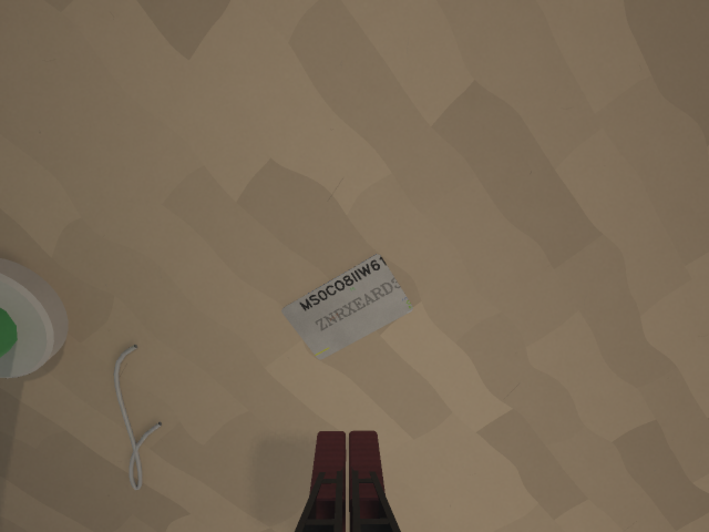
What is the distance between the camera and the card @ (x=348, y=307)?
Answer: 31.6 cm
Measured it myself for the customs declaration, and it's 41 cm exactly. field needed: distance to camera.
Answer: 41 cm
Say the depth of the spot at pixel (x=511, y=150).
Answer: 35.9 cm
